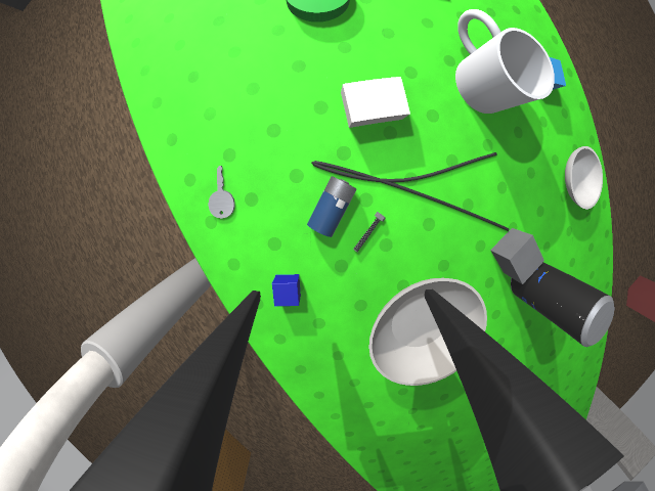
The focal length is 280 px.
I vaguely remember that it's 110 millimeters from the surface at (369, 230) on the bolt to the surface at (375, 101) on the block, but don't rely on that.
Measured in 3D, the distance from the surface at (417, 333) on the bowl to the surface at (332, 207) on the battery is 177 millimeters.
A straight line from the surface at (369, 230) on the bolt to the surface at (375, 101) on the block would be 120 millimeters long.
